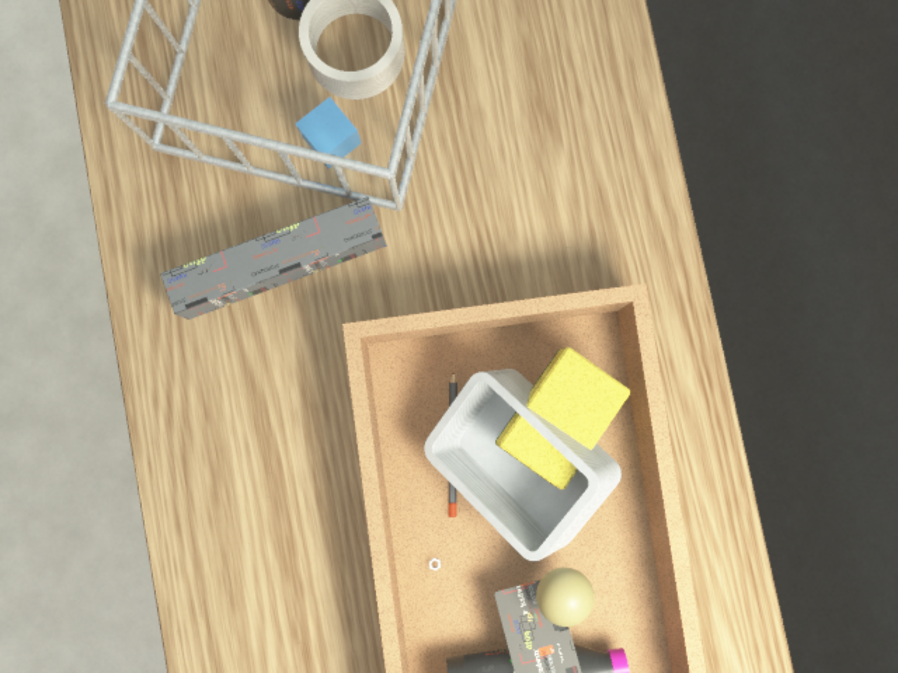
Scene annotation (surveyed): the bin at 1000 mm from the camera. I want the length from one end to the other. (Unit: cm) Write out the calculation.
Depth = 100.0 cm (given)
Endpoints: (453, 402), (585, 522)
Size in the image = sqrt((585 - 453)**2 + (522 - 402)**2) = 178 px
Focal length ~ 930 px
Physical size = depth * size in the image / focal length = 100.0 * 178 / 930 = 19.1 cm
